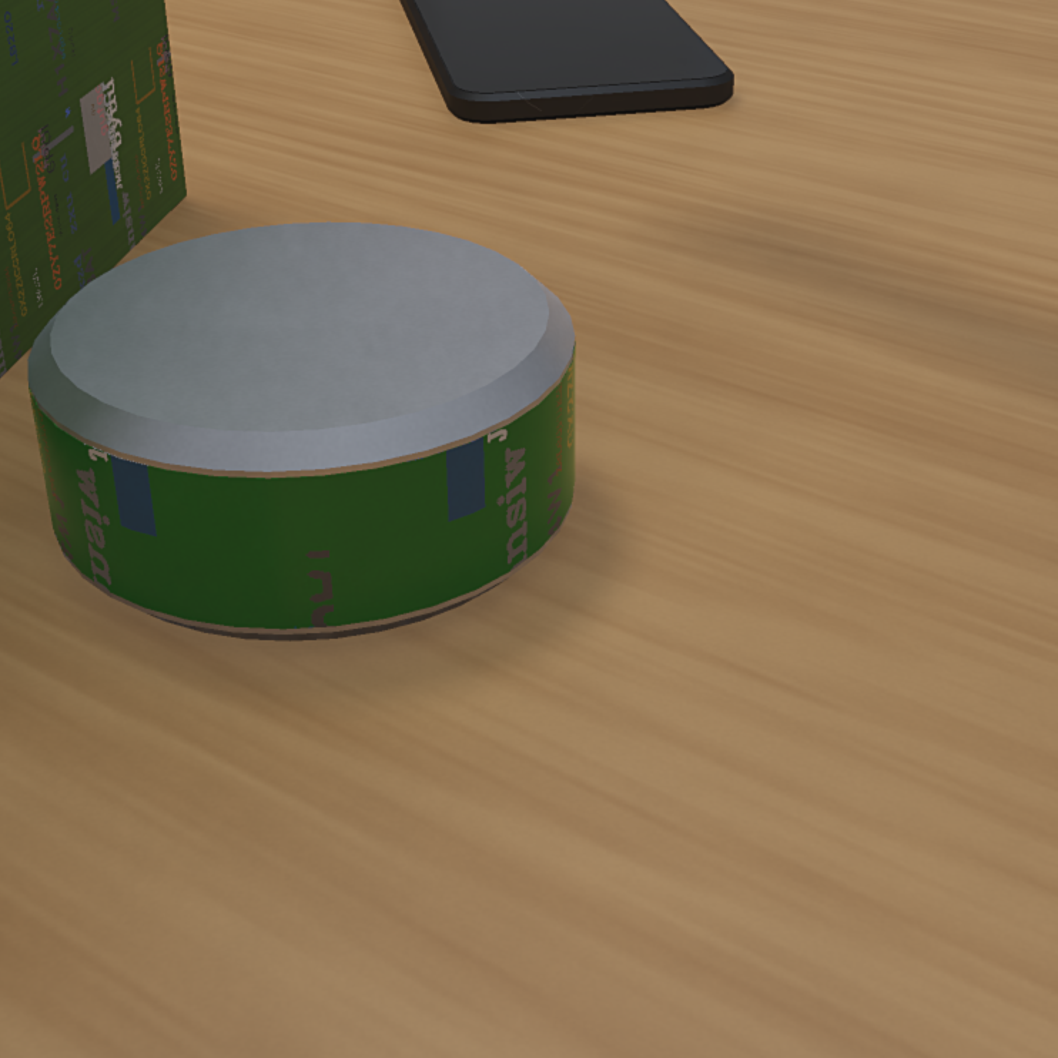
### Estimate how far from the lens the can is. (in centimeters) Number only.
24.3

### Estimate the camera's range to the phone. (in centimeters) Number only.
50

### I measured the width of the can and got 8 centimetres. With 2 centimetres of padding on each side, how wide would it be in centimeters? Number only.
12

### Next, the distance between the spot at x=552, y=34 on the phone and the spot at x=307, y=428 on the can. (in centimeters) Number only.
28.8

